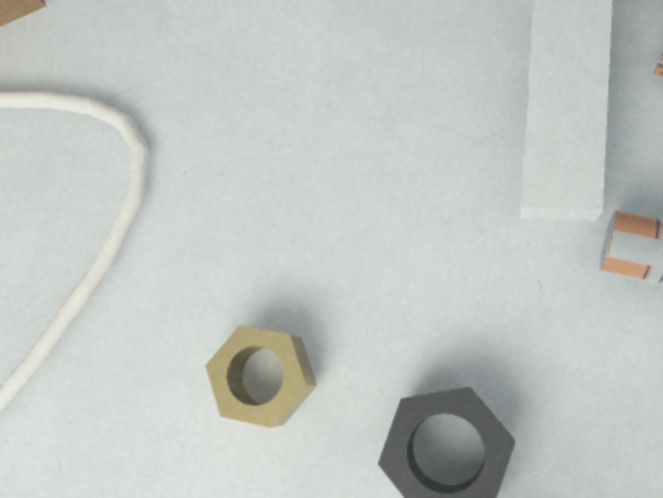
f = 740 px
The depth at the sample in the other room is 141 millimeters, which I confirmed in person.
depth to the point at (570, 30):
254 millimeters
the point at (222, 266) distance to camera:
283 millimeters
